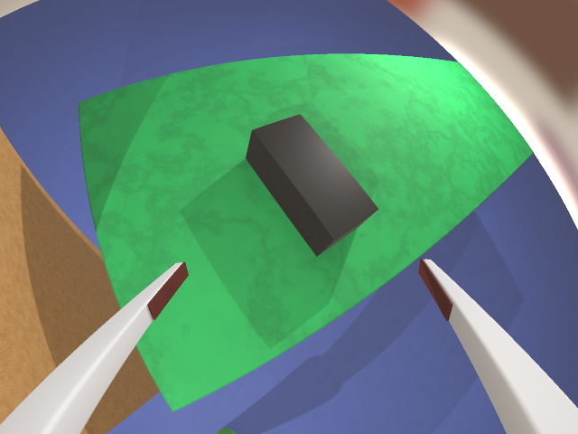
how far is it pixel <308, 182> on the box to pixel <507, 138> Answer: Approx. 958 millimetres
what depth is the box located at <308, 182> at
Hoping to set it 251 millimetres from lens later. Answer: Approx. 382 millimetres
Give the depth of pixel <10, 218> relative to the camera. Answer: Approx. 334 millimetres
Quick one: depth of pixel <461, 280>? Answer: Approx. 1609 millimetres
